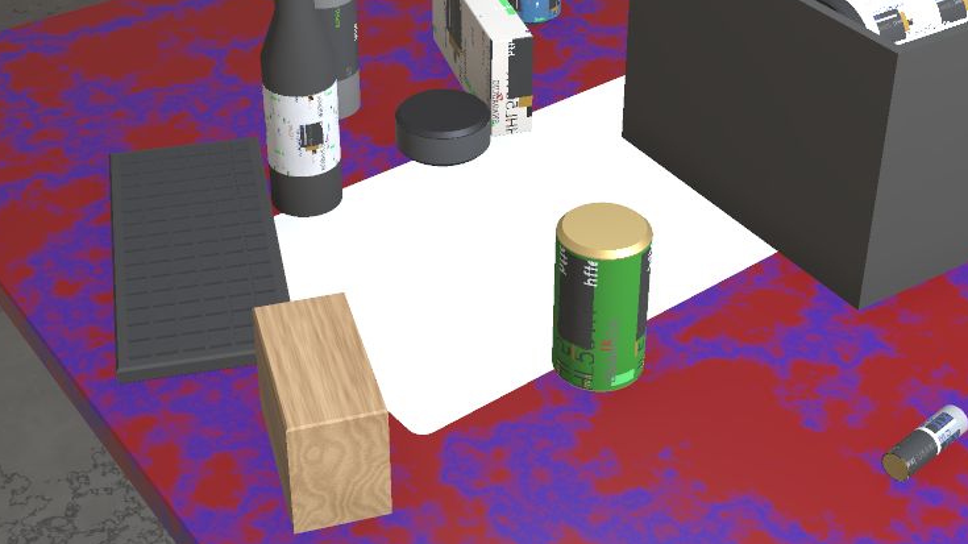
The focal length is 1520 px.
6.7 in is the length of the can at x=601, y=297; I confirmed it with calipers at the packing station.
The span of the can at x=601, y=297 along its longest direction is 6.7 in.
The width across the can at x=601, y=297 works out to 3.2 in.
